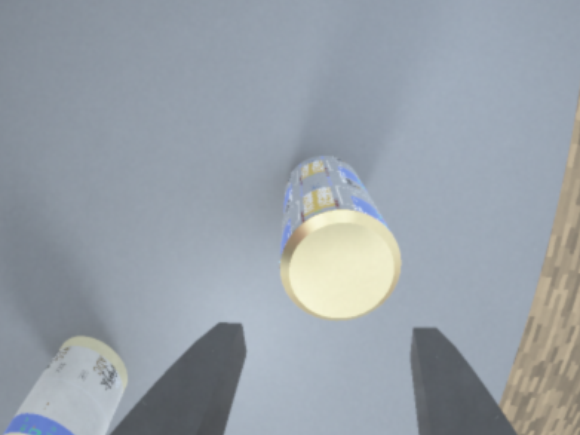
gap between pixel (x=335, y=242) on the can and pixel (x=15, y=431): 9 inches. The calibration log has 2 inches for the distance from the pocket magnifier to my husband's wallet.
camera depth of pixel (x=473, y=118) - 11 inches
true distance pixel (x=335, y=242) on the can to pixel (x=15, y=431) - 9 inches
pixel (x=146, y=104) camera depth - 11 inches
